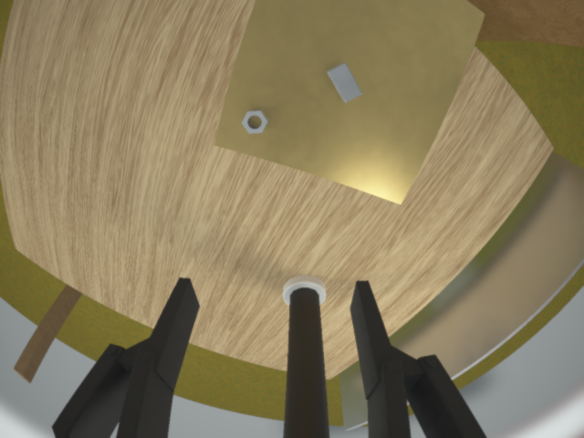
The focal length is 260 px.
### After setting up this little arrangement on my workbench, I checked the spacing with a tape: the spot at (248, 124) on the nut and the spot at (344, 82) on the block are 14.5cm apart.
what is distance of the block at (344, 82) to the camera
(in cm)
31.2cm.

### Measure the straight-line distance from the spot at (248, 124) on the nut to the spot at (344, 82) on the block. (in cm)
I'll go with the given 14.5cm.

